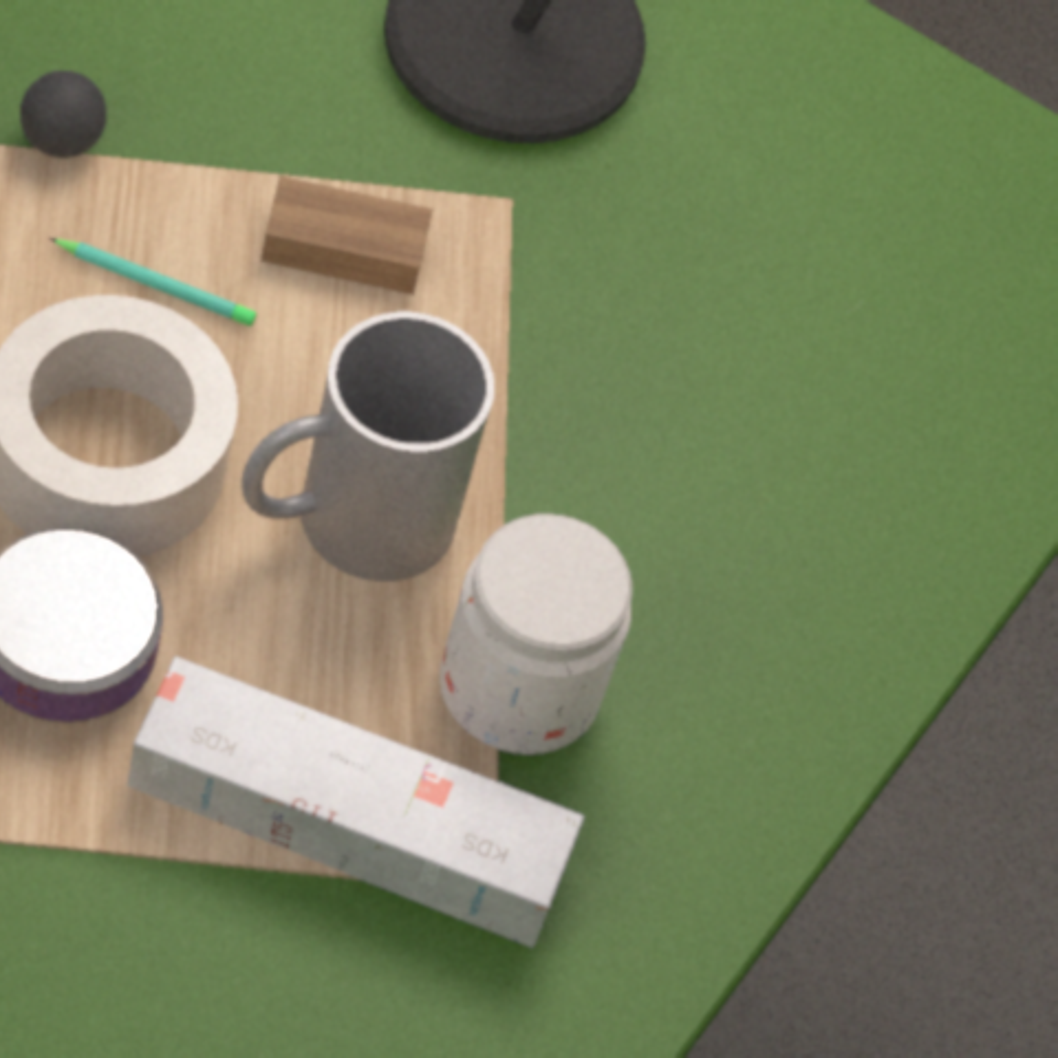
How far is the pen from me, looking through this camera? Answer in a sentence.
It's 6 feet away.
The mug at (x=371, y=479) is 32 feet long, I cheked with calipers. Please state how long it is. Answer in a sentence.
Roughly 0.4 feet. The 32 feet figure must have the wrong number or unit.
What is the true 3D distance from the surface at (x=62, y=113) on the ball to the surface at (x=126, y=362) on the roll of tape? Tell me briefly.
About 0.5 feet.
